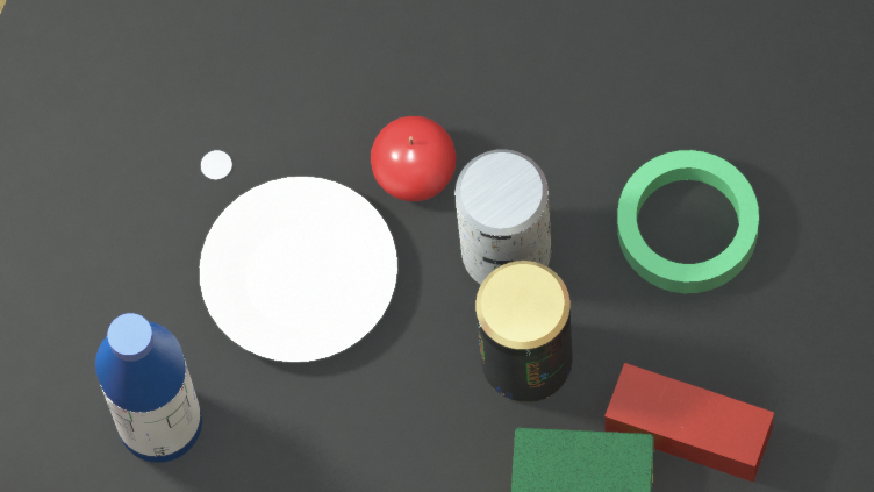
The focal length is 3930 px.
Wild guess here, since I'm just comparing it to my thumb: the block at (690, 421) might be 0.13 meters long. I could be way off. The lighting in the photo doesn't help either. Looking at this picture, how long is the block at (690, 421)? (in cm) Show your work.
Distance from the camera ≈ 280.0 cm
Edges: (612, 396), (765, 447)
Apparent size = √((765 - 612)² + (447 - 396)²) = 161 px
Actual size = distance from the camera × apparent size / focal length = 280.0 × 161 / 3930 = 11.5 cm
